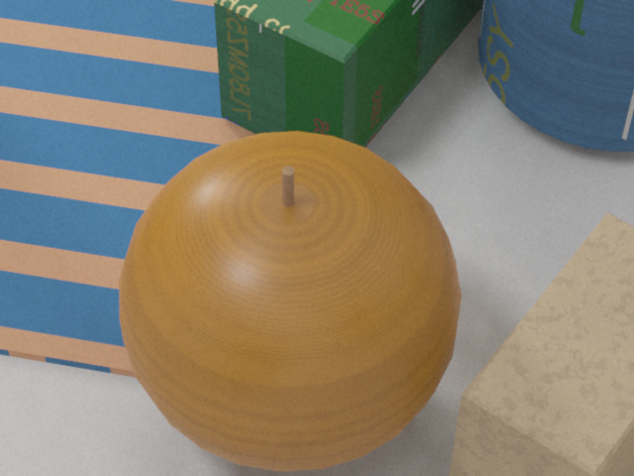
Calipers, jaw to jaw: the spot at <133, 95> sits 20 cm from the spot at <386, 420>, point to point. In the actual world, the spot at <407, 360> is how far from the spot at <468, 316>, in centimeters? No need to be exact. 10
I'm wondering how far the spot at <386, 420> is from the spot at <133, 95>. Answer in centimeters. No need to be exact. 20
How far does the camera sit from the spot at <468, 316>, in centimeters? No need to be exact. 53
